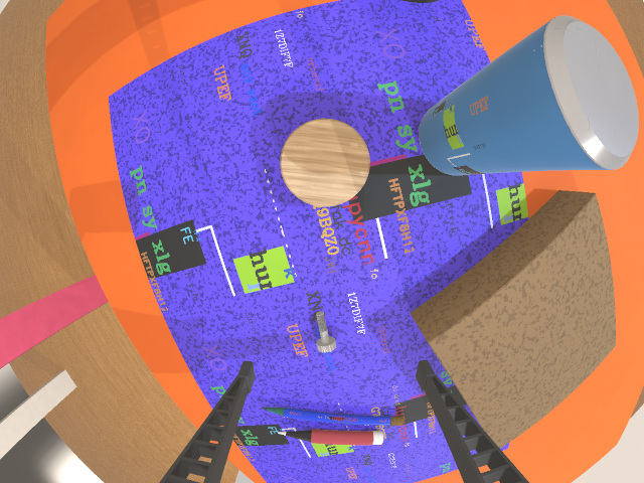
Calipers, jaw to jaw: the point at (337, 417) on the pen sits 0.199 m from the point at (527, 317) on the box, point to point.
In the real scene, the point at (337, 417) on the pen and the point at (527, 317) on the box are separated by 0.199 m, point to point.
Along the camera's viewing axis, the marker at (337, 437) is 0.237 m out.
